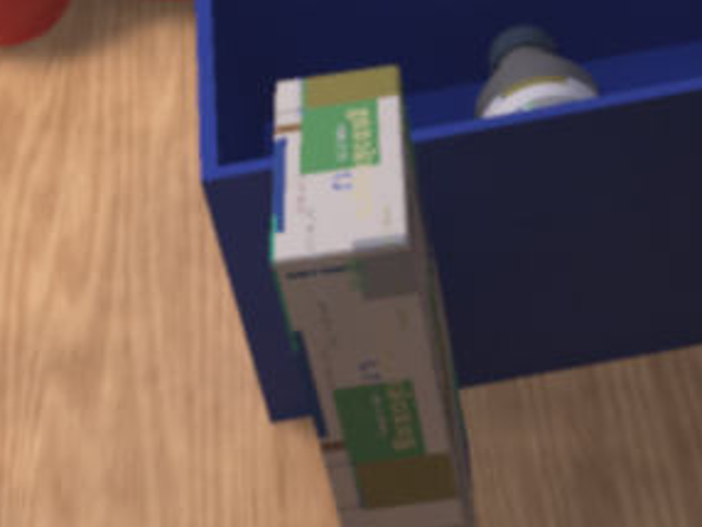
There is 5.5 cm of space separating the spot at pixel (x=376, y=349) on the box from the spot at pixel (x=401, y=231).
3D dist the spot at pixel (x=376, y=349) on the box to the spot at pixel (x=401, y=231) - 5.5 cm
